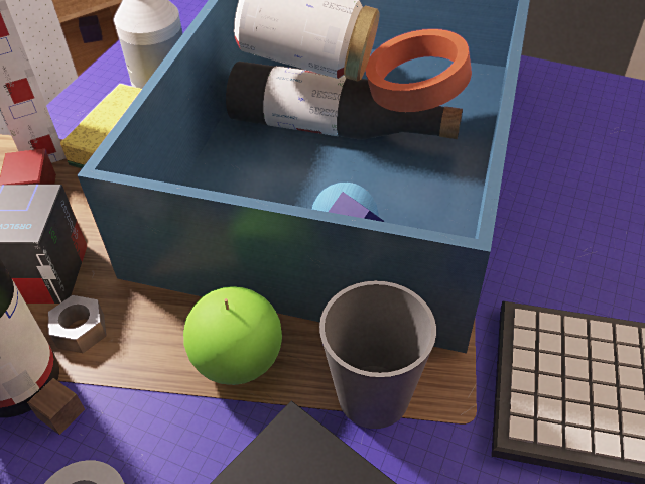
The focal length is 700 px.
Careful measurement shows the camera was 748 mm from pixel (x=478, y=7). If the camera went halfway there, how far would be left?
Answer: 374 mm.
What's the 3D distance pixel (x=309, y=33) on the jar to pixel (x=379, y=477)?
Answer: 365 mm.
